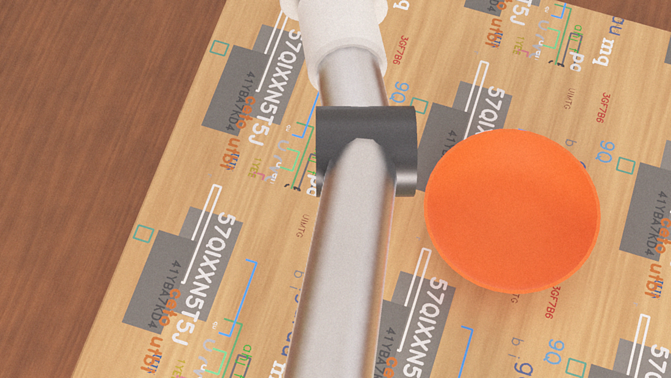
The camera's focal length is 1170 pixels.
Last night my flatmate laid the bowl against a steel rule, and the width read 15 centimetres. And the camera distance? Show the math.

Real size ≈ 15.0 cm (your figure)
Edges: (424, 211), (599, 211)
Size in pixels = 599 - 424 = 175 px
Depth = focal length × real size / size in pixels = 1170 × 15.0 / 175 = 100.3 cm
